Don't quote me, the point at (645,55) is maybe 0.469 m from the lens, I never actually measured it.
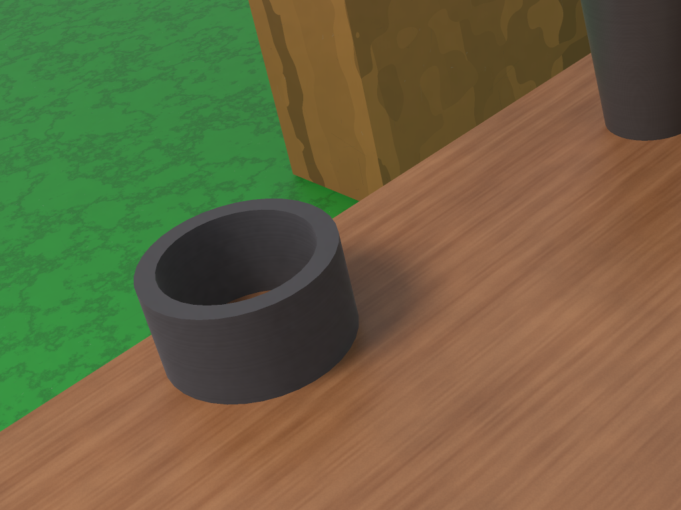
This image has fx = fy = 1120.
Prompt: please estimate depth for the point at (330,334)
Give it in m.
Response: 0.501 m

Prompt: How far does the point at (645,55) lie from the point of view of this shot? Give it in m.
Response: 0.584 m

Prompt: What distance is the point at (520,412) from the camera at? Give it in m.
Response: 0.46 m

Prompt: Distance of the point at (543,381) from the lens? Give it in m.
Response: 0.473 m

